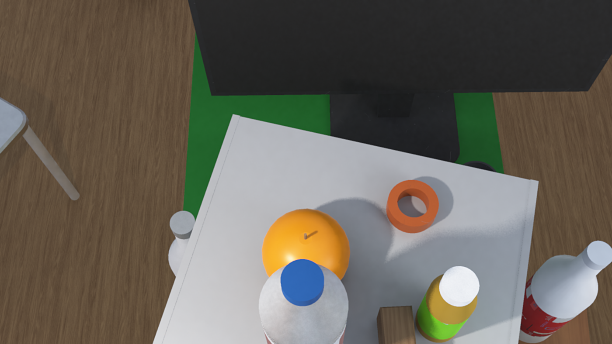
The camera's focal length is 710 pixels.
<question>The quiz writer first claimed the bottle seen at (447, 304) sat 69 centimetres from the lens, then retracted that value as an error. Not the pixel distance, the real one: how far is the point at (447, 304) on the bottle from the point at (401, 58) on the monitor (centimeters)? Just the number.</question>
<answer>55.3</answer>
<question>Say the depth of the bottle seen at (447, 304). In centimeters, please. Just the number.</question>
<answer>58.1</answer>
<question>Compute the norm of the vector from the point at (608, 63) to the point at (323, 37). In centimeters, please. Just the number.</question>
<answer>167.5</answer>
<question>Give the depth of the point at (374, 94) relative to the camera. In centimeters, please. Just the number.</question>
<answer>125.5</answer>
